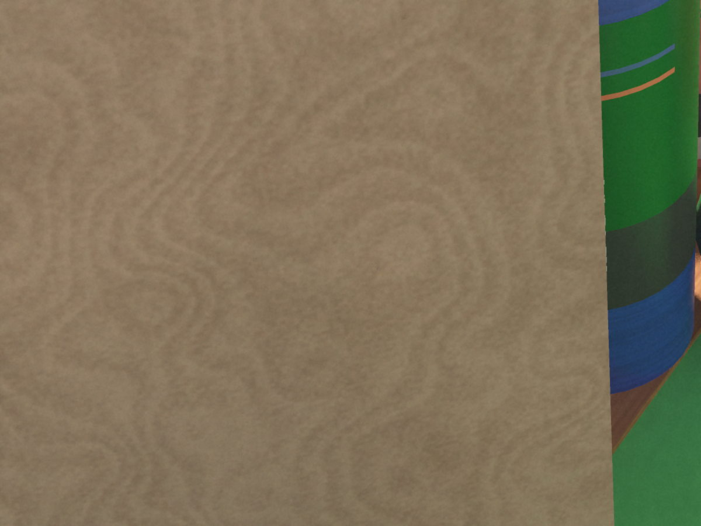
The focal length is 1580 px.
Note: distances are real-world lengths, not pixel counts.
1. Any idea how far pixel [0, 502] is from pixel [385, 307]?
3.6 inches
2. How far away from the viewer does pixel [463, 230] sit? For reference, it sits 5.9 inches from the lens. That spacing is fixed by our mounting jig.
5.9 inches
